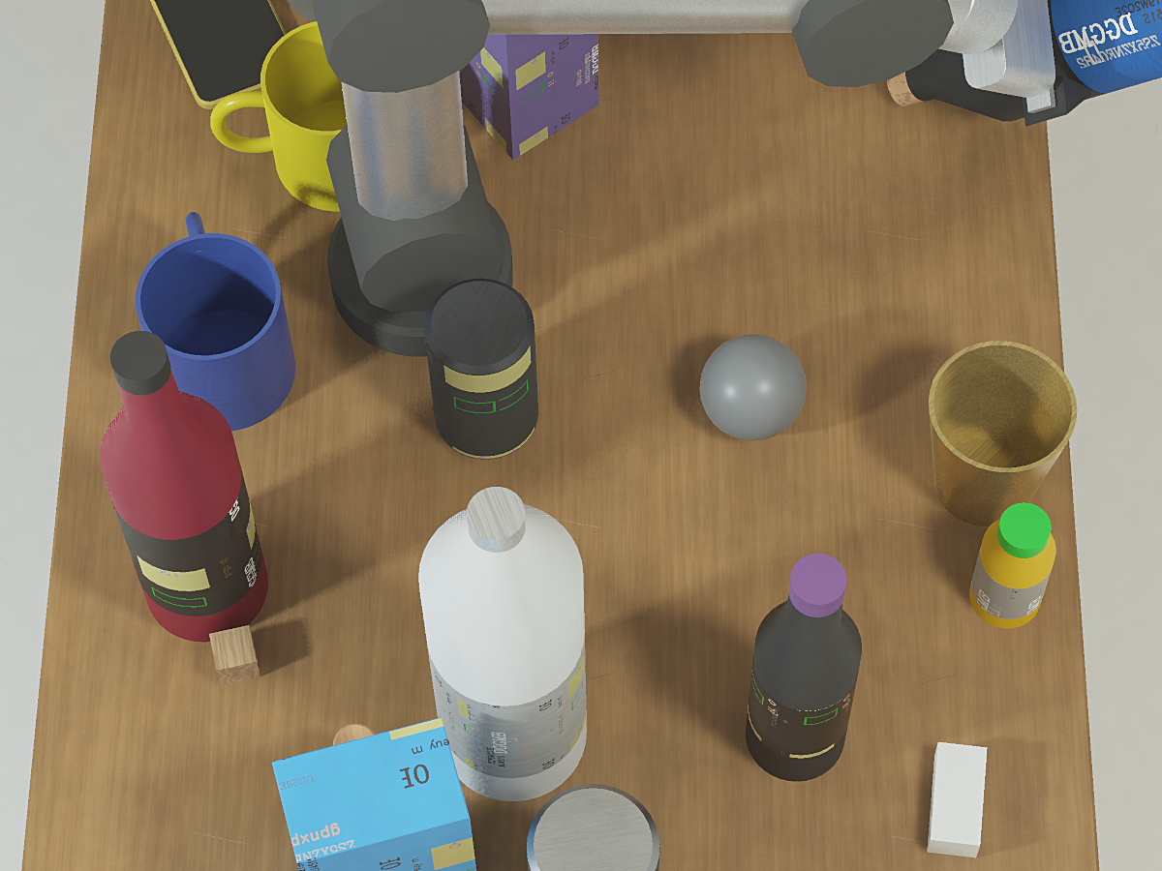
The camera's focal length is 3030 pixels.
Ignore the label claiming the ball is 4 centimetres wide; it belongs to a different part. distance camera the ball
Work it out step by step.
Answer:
Actual span ≈ 6.5 cm
Edge pixels: (700, 387), (806, 387)
Span in the image = 806 - 700 = 106 px
Depth = focal length · actual span / span in the image = 3030 · 6.5 / 106 = 185.8 cm
